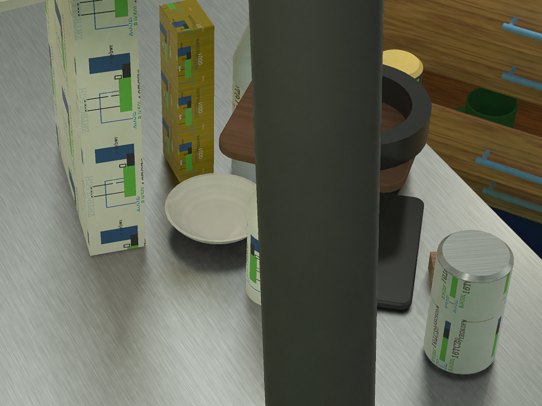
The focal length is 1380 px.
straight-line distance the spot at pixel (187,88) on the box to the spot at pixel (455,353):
37 cm
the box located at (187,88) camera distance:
135 cm
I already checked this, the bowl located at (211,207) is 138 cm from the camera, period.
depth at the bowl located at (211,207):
138 cm
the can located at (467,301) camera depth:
116 cm
